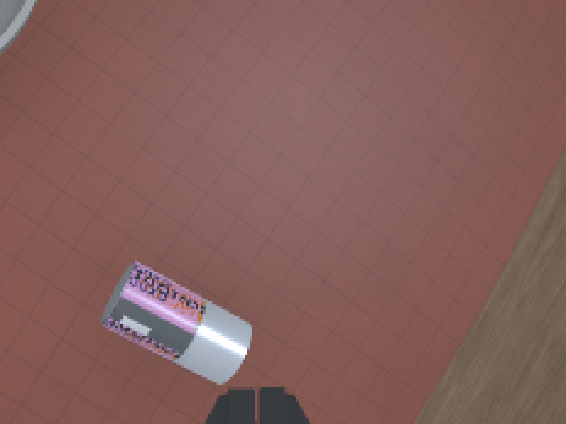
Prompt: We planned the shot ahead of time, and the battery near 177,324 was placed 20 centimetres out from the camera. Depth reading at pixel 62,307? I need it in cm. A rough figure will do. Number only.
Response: 21

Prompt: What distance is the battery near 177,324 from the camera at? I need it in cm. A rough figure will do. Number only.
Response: 20

